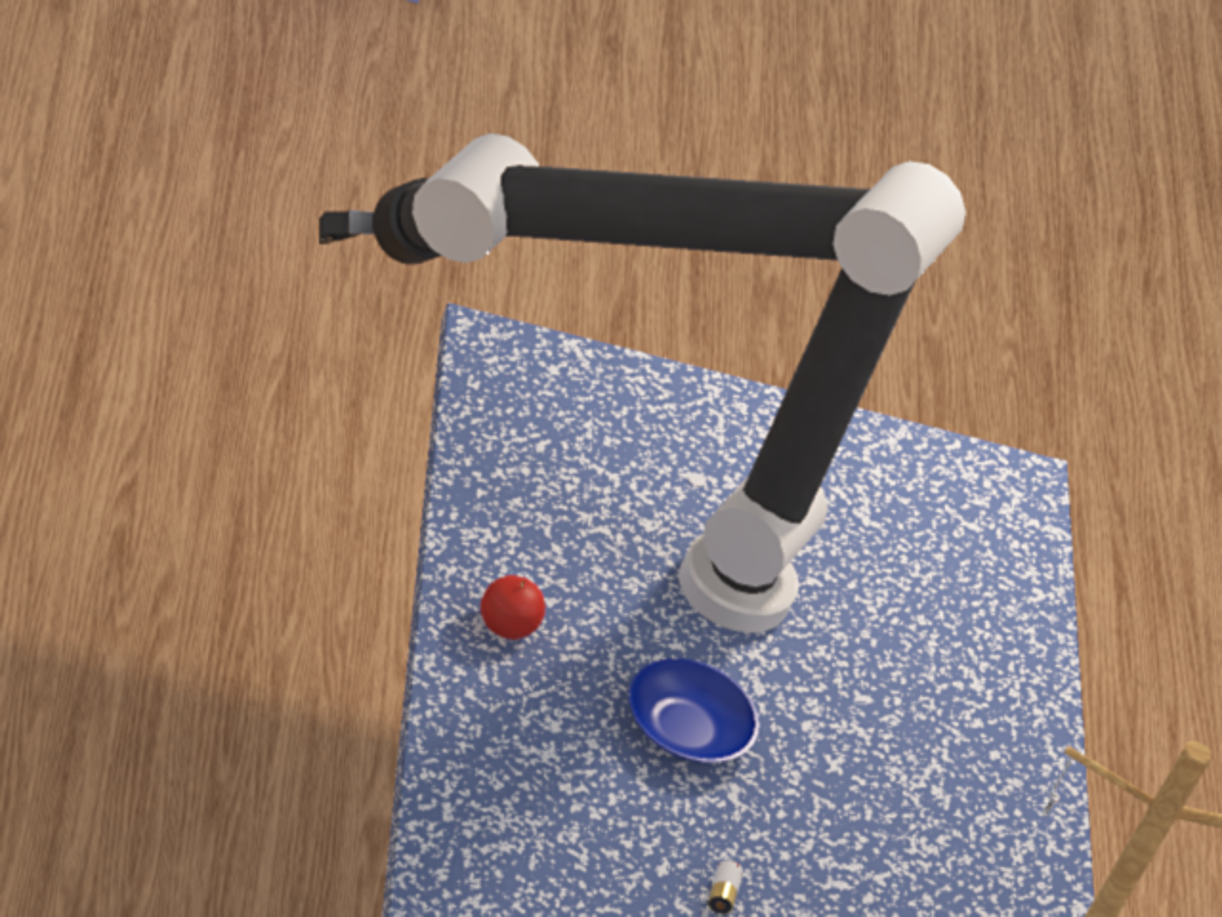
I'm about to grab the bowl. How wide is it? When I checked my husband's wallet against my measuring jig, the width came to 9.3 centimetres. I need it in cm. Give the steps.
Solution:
Distance ≈ 435.0 cm
Endpoints: (647, 665), (738, 755)
Apparent size = √((738 - 647)² + (755 - 665)²) = 128 px
Focal length ≈ 4280 px
True size = distance · apparent size / focal length = 435.0 · 128 / 4280 = 13.0 cm
